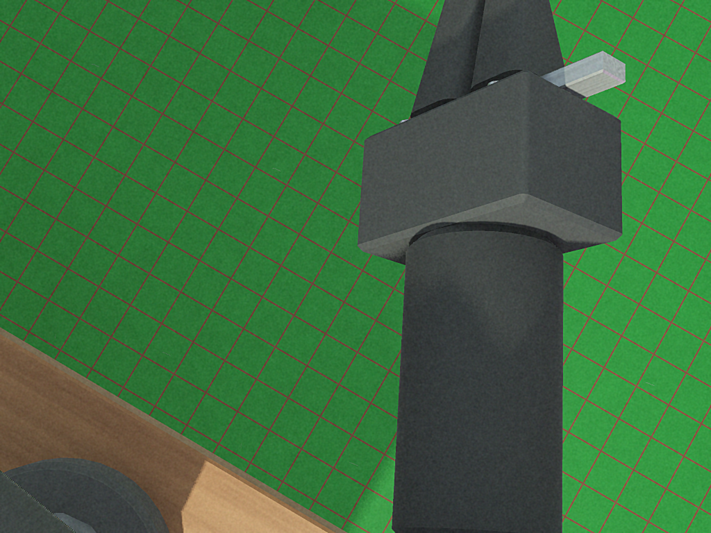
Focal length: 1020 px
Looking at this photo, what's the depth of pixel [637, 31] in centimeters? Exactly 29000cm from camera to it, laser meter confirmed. About 156.9cm, going by the photo. Is 29000cm a typo?
